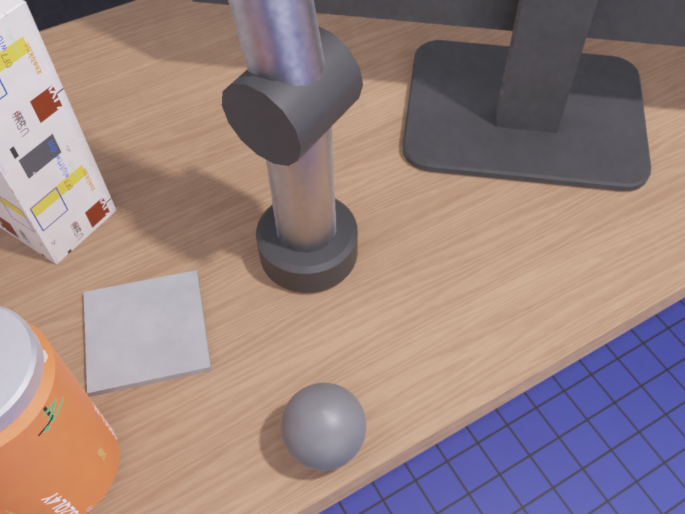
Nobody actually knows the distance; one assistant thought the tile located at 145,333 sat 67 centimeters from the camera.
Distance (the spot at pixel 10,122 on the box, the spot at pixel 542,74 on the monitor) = 41 centimeters
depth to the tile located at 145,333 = 56 centimeters
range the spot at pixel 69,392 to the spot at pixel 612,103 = 53 centimeters
